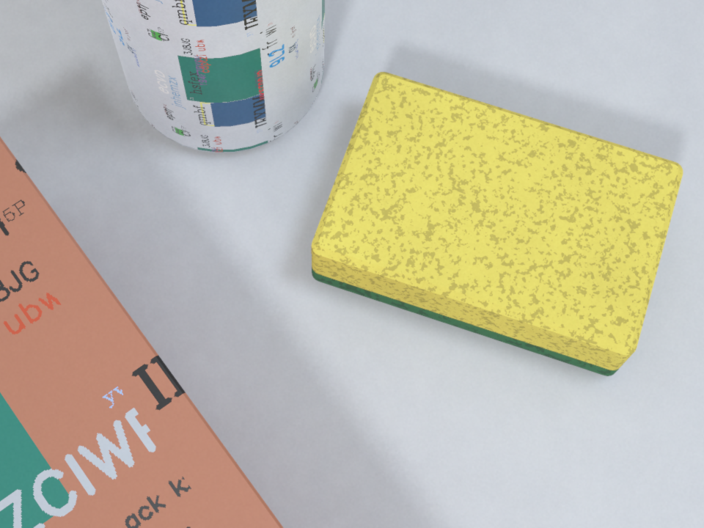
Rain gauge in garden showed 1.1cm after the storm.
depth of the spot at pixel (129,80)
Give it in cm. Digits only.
37.9
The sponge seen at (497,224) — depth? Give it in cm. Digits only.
36.2
